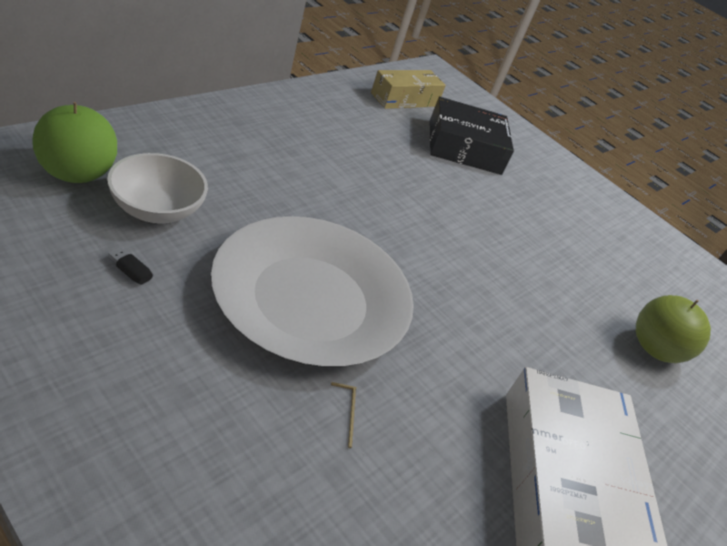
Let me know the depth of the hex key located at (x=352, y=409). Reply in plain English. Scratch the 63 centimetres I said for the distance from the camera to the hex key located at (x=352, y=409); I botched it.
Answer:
Depth: 50.4 centimetres.
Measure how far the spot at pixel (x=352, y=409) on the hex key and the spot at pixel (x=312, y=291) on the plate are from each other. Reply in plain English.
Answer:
About 12.2 centimetres, straight-line.
